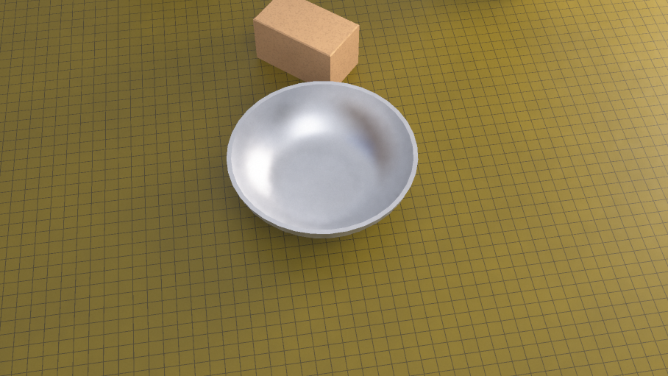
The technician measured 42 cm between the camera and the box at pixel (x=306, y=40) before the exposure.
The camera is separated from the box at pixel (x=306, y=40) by 42 cm.
